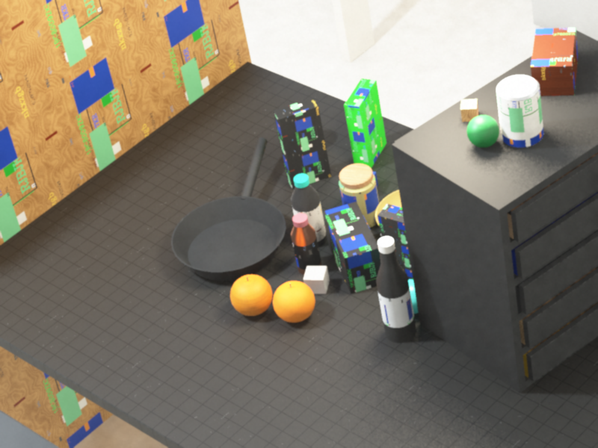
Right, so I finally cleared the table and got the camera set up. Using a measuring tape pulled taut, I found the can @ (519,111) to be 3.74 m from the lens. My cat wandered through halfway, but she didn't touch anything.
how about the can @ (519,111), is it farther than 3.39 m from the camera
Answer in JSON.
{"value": true}
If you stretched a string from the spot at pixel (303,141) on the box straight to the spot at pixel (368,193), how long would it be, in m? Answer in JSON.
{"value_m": 0.26}
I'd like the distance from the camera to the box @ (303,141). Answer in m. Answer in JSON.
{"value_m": 4.59}
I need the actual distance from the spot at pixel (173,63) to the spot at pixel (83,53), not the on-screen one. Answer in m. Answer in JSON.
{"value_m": 0.34}
